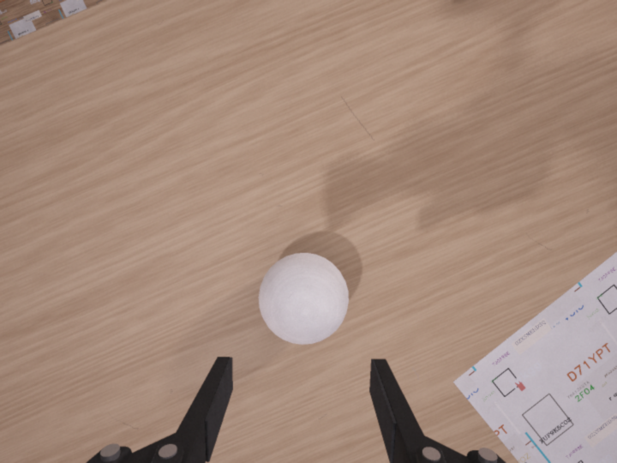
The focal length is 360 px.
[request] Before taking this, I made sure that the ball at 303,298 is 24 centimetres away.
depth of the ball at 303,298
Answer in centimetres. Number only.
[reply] 24
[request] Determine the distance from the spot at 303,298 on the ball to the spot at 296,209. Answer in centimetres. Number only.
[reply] 9
